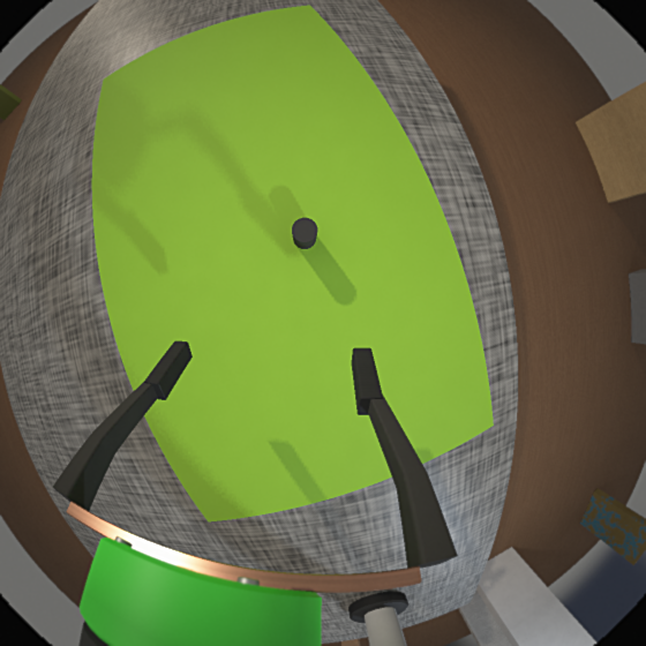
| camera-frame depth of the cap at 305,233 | 16.7 centimetres |
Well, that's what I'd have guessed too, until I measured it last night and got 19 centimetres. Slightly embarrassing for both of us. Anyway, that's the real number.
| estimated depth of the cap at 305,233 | 19 centimetres |
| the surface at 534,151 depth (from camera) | 94.2 centimetres |
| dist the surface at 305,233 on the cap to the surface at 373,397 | 12.9 centimetres |
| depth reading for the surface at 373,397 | 12.6 centimetres |
